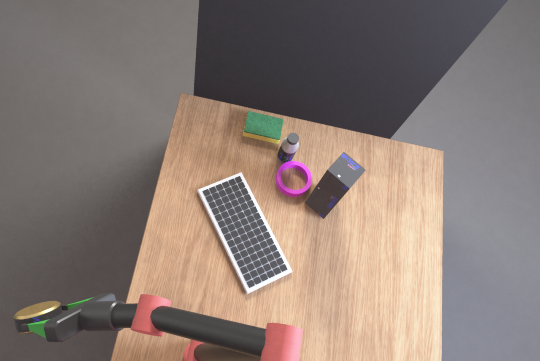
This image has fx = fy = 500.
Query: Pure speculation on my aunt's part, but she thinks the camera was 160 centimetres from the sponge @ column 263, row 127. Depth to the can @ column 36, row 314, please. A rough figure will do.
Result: Approx. 94 centimetres
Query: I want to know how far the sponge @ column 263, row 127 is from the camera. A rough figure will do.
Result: Approx. 142 centimetres
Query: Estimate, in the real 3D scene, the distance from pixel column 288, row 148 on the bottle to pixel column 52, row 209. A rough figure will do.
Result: Approx. 118 centimetres
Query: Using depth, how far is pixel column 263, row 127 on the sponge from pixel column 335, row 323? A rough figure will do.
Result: Approx. 56 centimetres
